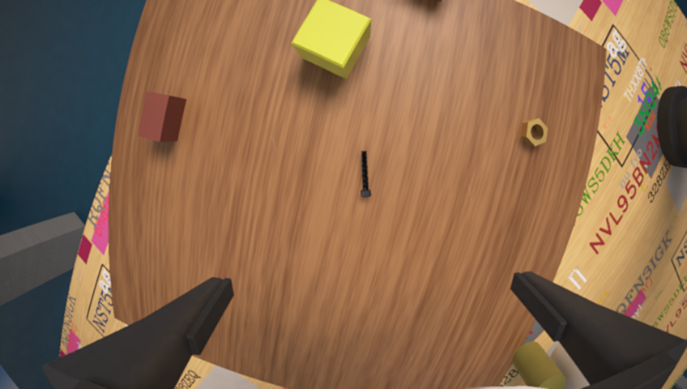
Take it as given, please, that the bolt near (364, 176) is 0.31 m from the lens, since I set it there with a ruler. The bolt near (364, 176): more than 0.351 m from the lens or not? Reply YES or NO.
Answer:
NO
